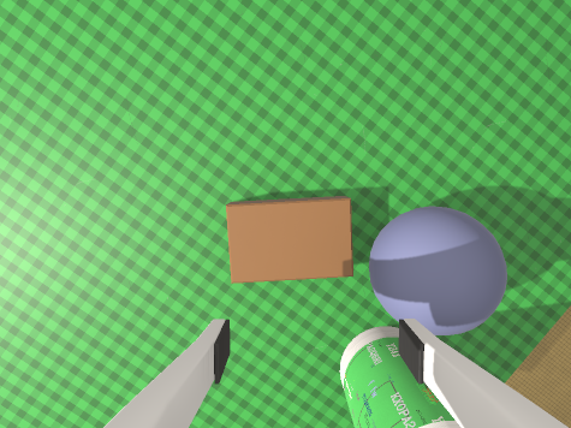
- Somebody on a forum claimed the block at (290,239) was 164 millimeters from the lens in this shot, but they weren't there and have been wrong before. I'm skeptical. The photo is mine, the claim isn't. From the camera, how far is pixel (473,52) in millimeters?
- Approx. 203 mm
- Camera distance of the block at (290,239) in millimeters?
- Approx. 191 mm
